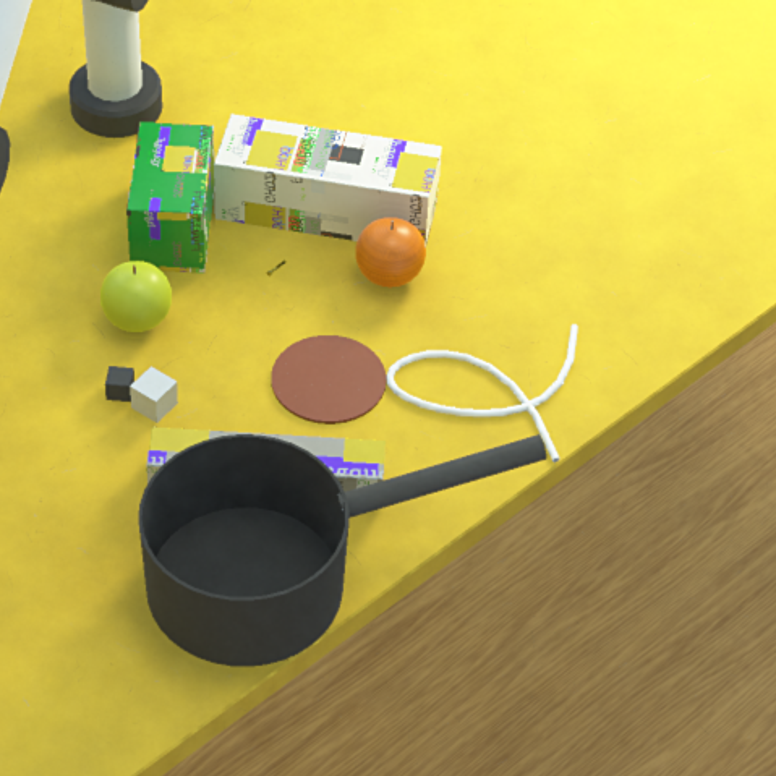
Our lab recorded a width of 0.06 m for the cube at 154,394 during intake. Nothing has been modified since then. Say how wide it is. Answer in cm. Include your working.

Actual span = 6.0 cm, as given
There's nothing to calculate: the width is 6.0 cm.
